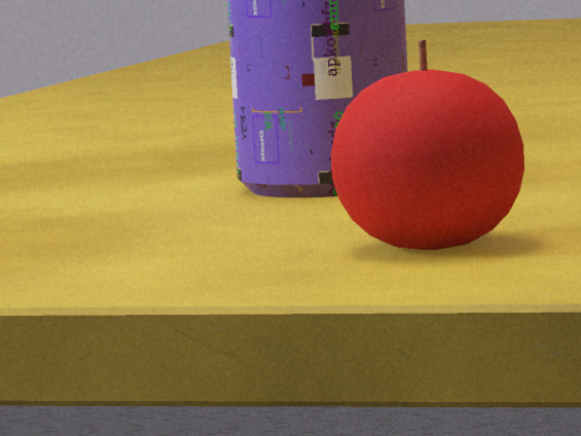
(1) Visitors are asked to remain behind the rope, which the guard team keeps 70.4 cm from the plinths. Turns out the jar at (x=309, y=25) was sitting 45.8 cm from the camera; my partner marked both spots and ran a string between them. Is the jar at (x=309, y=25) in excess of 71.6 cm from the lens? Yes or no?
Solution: no
